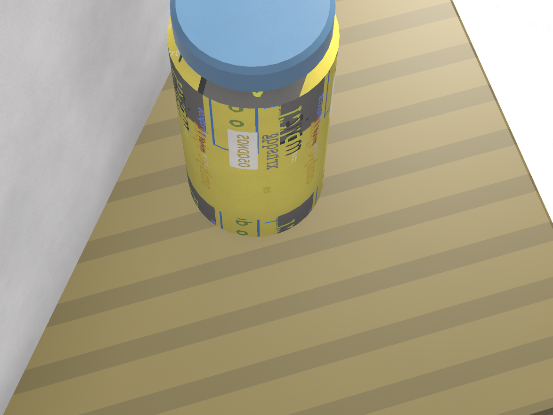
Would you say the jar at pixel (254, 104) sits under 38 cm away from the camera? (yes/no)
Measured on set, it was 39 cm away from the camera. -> no
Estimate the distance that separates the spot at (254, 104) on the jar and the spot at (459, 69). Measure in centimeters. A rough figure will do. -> 19 cm
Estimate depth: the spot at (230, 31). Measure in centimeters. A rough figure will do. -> 38 cm
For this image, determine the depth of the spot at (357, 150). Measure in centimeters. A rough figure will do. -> 53 cm
